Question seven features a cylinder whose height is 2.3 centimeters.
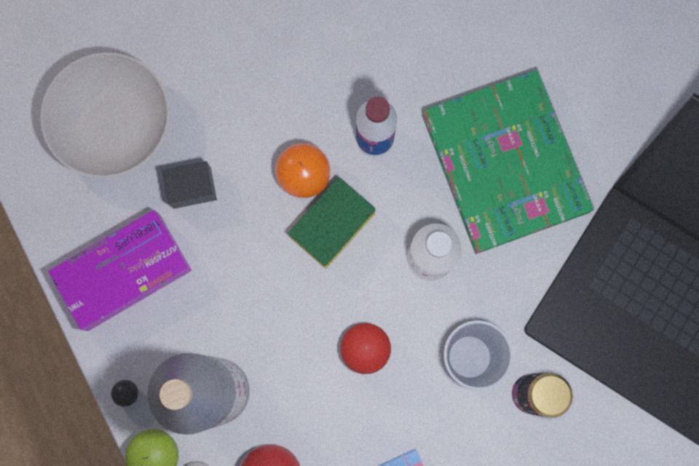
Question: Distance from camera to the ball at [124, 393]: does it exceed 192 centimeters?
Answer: No

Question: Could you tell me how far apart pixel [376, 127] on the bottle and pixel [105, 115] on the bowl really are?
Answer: 39 centimeters

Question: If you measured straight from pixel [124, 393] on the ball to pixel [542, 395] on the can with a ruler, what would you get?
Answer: 53 centimeters

